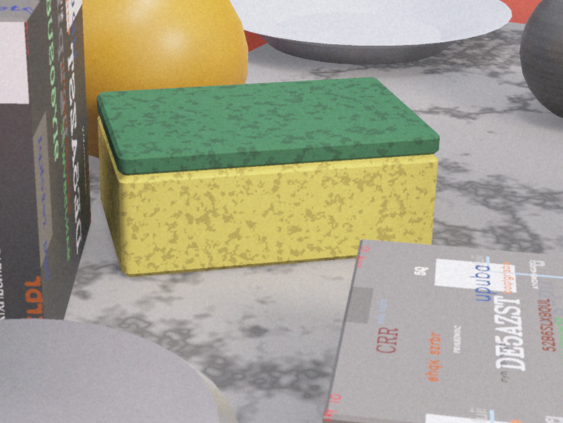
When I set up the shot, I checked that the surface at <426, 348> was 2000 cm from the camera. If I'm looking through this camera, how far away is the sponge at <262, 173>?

Roughly 33.5 cm from the viewpoint.

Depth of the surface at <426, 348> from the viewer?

I think there's been a mix-up: it looks like 24.6 cm, not 2000 cm.

